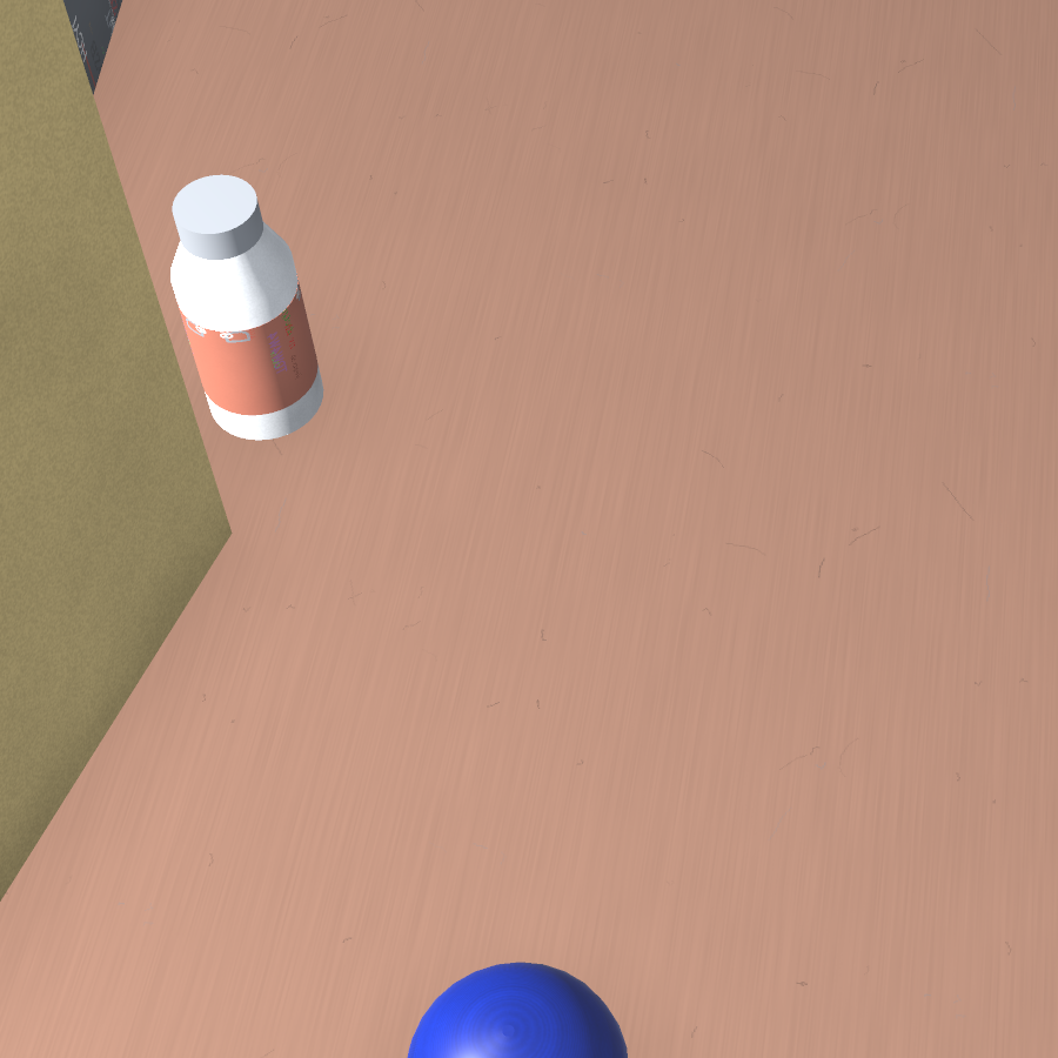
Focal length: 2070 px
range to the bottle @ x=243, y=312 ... 75 centimetres
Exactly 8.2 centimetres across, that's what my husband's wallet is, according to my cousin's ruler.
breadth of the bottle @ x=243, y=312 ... 4.3 centimetres
